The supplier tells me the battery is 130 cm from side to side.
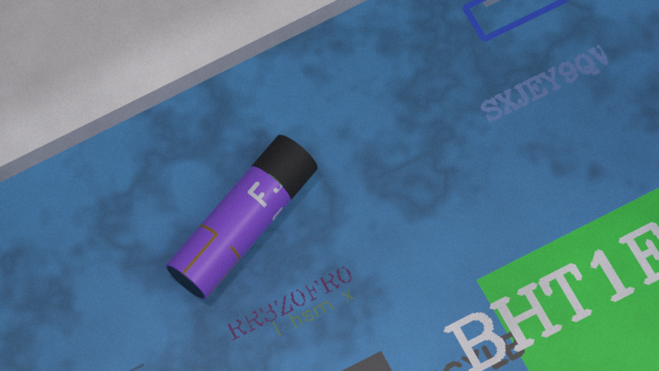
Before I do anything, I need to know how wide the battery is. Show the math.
130 cm can't be right, so I'll go by the picture.
Distance from the camera ≈ 72.7 cm
Edge pixels: (222, 199), (262, 233)
Size in pixels = √((262 - 222)² + (233 - 199)²) = 52 px
Focal length ≈ 1850 px
Actual size = distance from the camera · size in pixels / focal length = 72.7 · 52 / 1850 = 2.0 cm
